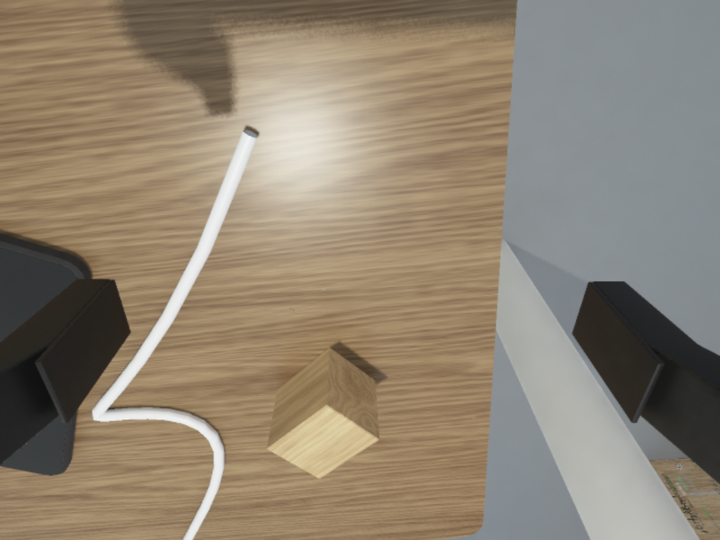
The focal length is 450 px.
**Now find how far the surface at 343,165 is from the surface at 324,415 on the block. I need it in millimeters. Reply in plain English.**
The distance is about 109 mm.

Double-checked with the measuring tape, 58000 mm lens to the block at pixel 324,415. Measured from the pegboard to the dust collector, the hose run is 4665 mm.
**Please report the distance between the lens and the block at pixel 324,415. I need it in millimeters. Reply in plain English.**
Roughly 198 mm. The 58000 mm figure must have the wrong number or unit.

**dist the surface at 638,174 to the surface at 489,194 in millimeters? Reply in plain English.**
They're about 808 mm apart.

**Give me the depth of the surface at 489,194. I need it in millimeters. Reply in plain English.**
About 186 mm.

